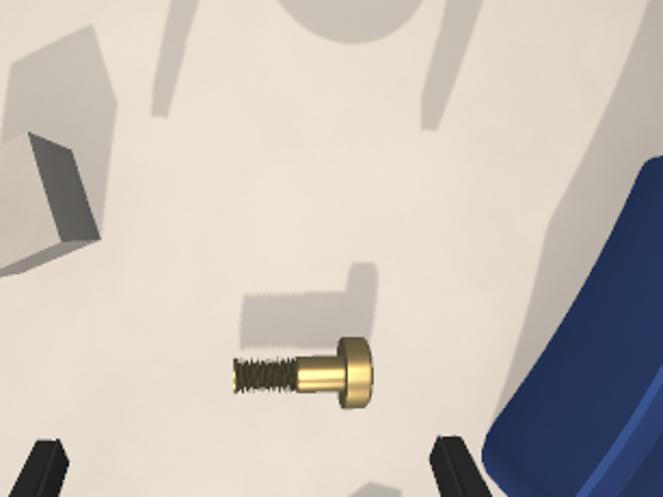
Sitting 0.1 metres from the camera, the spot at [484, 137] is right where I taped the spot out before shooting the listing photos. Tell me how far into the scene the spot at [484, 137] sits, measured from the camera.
0.1 metres

